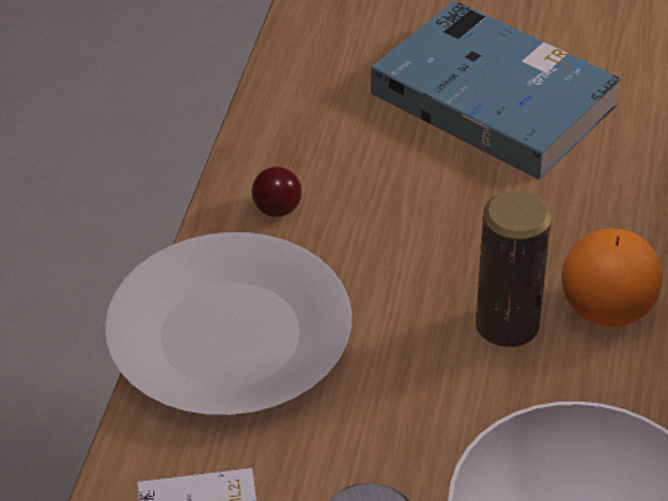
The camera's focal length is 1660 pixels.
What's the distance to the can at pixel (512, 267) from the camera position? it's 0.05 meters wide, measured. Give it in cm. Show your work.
Actual size = 5.0 cm (given)
Edge pixels: (480, 266), (545, 271)
Apparent size = √((545 − 480)² + (271 − 266)²) = 65 px
Depth = focal length × actual size / apparent size = 1660 × 5.0 / 65 = 127.7 cm
